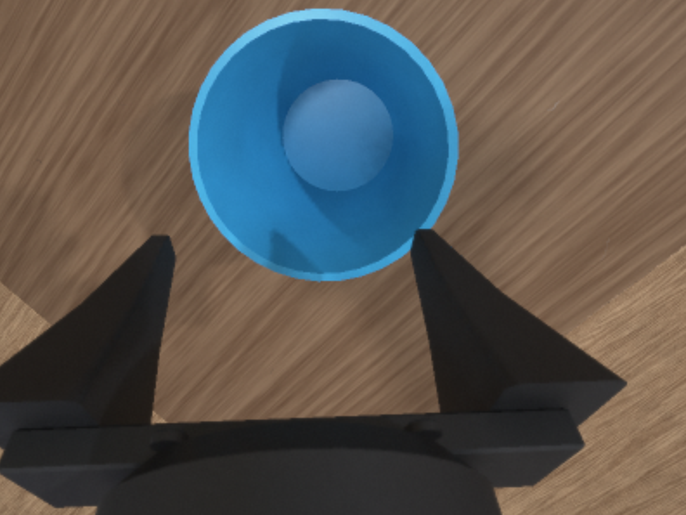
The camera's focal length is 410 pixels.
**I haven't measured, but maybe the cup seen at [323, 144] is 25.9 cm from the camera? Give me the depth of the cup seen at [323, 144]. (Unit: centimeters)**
21.3

